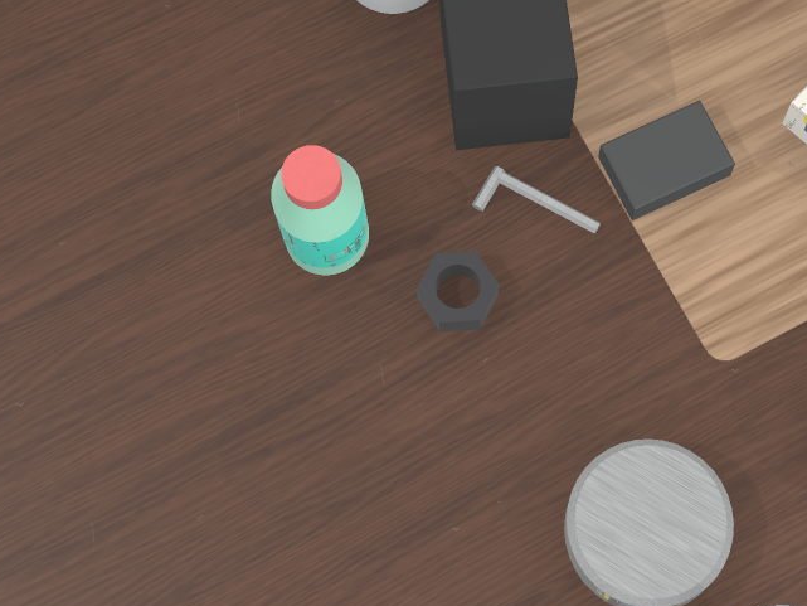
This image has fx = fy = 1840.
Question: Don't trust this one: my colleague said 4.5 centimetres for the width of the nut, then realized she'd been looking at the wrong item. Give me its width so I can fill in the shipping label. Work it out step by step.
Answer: Distance from the camera: about 98.9 cm
Edge pixels: (417, 293), (497, 289)
Size in the image = sqrt((497 - 417)^2 + (293 - 289)^2) = 80 px
Actual size = distance from the camera * size in the image / focal length = 98.9 * 80 / 1840 = 4.3 cm
